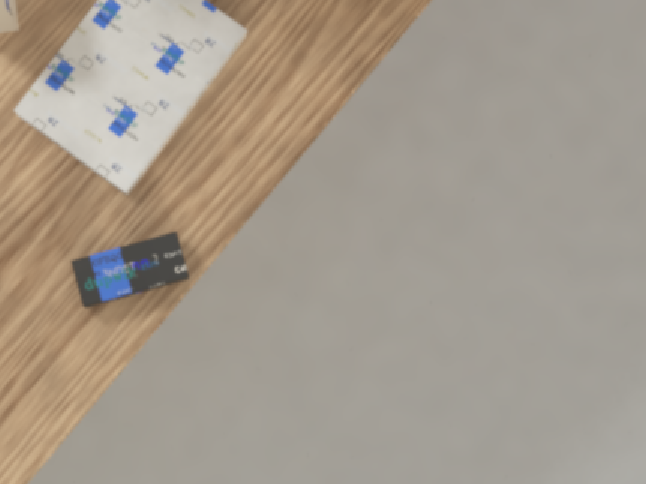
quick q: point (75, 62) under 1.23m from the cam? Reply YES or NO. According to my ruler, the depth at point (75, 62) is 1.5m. NO
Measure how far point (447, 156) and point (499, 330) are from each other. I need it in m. 0.31m
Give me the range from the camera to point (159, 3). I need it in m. 1.51m
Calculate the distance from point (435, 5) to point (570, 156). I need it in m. 0.35m
